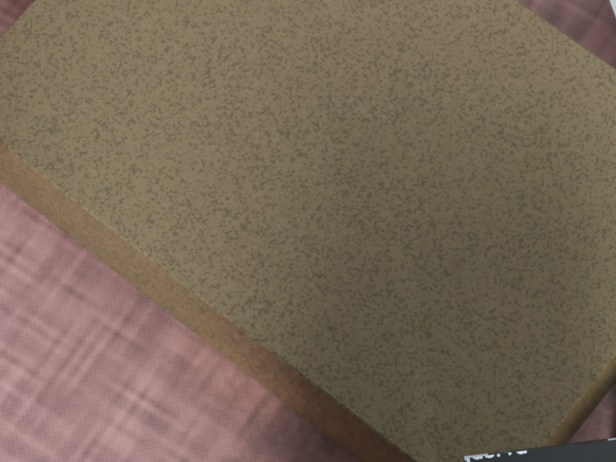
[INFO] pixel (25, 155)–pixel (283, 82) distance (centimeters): 9.8
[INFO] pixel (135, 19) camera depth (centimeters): 86
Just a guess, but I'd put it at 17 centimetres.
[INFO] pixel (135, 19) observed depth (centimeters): 86
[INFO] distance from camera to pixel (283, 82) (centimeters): 84.9
